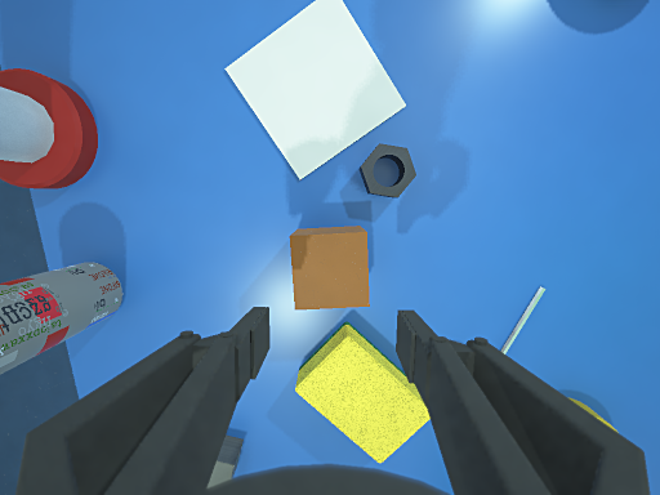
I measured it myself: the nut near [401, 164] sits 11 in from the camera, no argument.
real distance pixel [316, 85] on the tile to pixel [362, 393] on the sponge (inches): 11
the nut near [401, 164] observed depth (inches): 11
